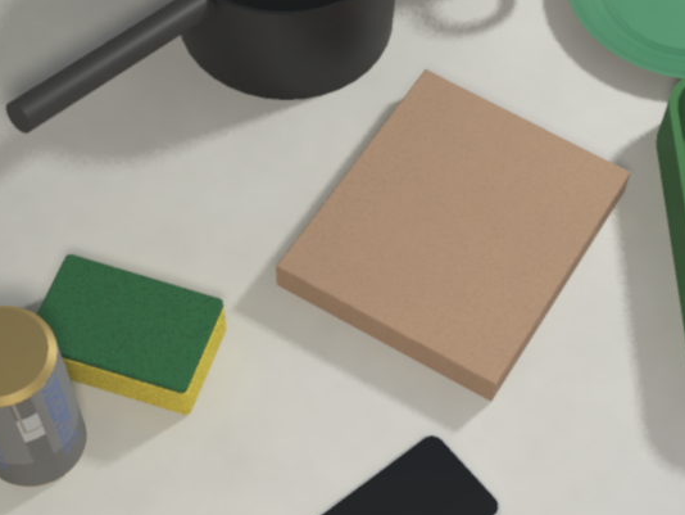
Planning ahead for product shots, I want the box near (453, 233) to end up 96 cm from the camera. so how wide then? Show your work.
Depth: about 98.4 cm
Opposite edges: (353, 165), (558, 295)
Size in the image = sqrt((558 - 353)^2 + (295 - 165)^2) = 243 px
Focal length: about 1420 px
Actual size = depth * size in the image / focal length = 98.4 * 243 / 1420 = 16.8 cm
